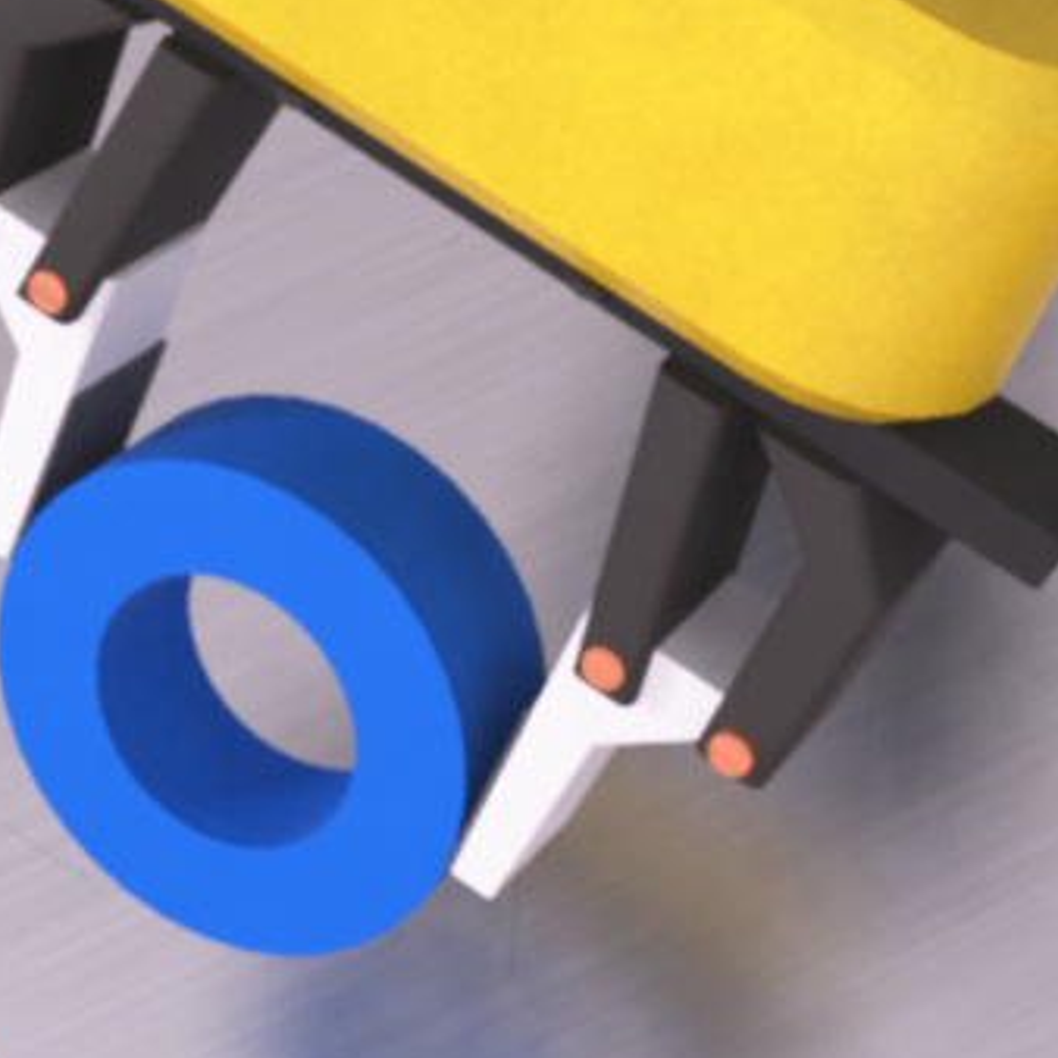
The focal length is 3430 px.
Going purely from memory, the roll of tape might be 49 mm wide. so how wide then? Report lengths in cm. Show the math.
Distance ~ 35.8 cm
Edge pixels: (82, 480), (452, 849)
Apparent span = sqrt((452 - 82)**2 + (849 - 480)**2) = 523 px
Actual span = distance * apparent span / focal length = 35.8 * 523 / 3430 = 5.5 cm
